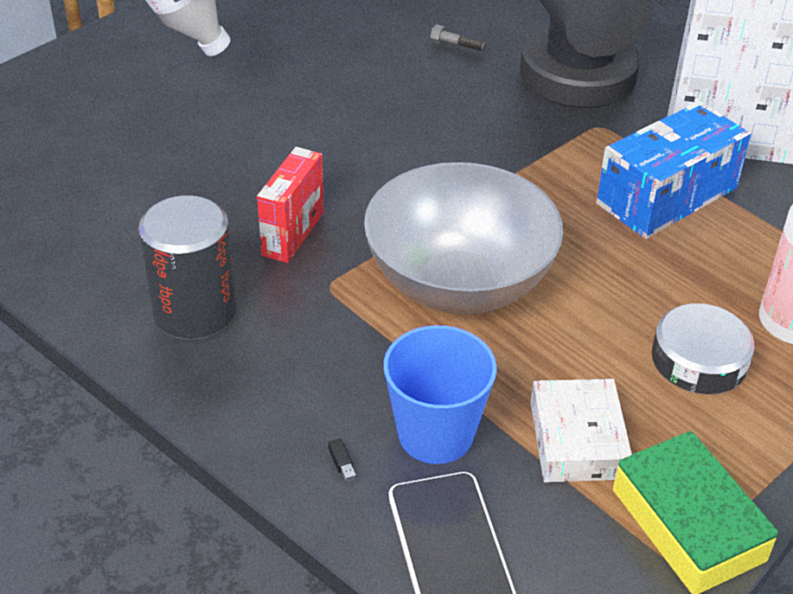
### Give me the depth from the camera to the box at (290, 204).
1125 mm

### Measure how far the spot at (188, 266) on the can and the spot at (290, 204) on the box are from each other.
141 mm

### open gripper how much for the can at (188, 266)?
72 mm

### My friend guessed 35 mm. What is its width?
72 mm

